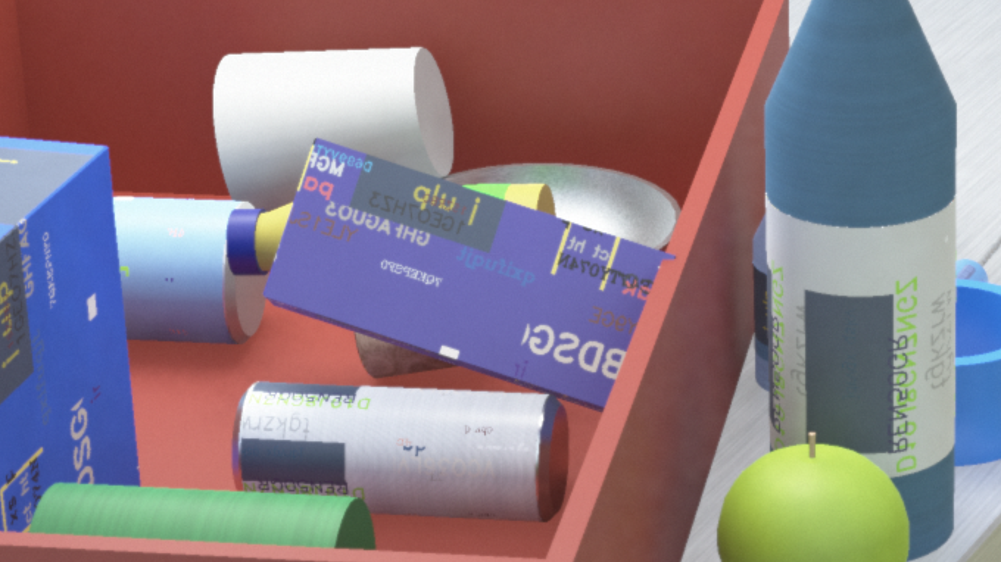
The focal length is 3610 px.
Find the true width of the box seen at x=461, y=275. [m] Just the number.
0.07
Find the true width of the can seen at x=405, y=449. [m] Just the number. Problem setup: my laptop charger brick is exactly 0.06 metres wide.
0.05
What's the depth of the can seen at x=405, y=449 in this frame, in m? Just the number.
1.48
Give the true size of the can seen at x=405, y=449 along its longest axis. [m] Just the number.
0.14
